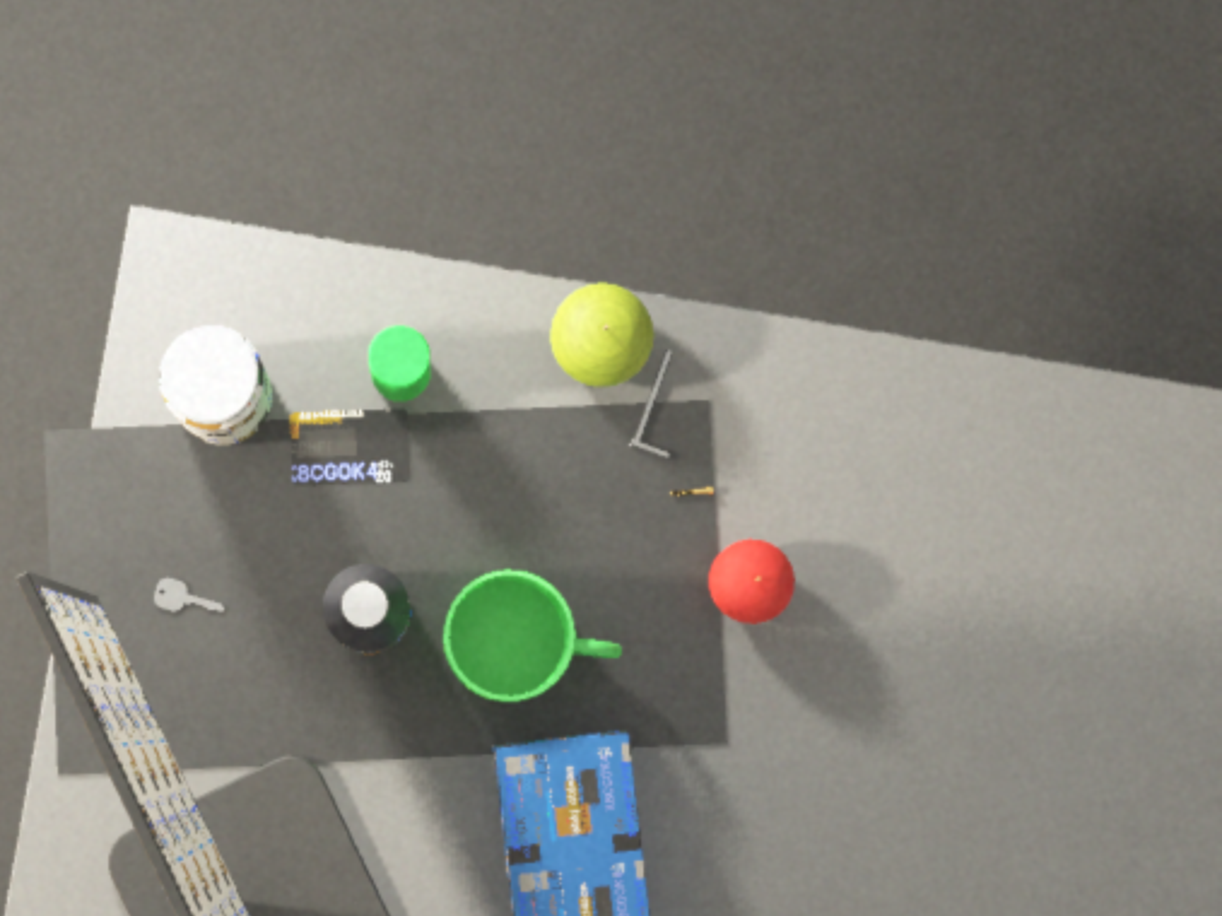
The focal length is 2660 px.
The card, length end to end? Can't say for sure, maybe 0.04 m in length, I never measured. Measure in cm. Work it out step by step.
Distance from the camera ≈ 195.5 cm
Endpoints: (293, 449), (407, 444)
Size in pixels = √((407 − 293)² + (449 − 444)²) = 114 px
Real size = distance from the camera × size in pixels / focal length = 195.5 × 114 / 2660 = 8.4 cm
